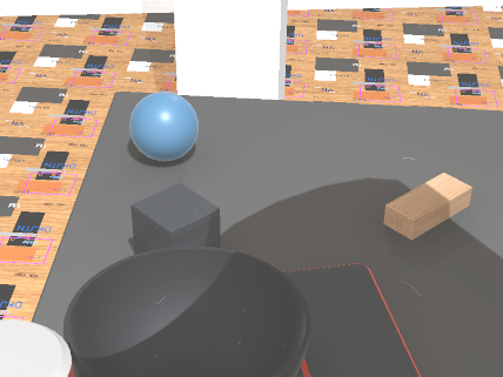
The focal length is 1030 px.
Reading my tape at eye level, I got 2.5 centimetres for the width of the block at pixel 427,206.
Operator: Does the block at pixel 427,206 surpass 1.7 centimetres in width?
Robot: Yes.
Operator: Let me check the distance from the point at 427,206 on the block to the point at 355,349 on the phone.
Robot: About 12.8 centimetres.
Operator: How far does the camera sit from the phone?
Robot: About 51.8 centimetres.
